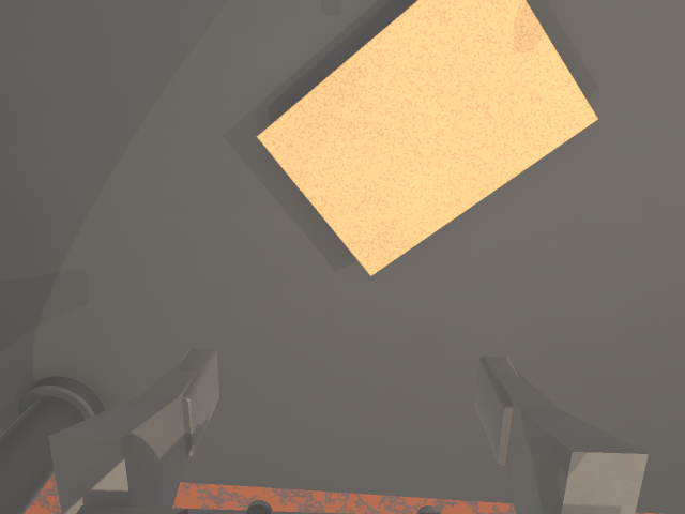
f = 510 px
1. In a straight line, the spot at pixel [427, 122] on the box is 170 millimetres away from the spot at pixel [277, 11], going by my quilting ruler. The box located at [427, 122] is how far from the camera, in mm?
424
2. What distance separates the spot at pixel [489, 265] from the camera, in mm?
526
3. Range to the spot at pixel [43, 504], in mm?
2019
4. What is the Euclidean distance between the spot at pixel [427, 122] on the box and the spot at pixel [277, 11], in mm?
170
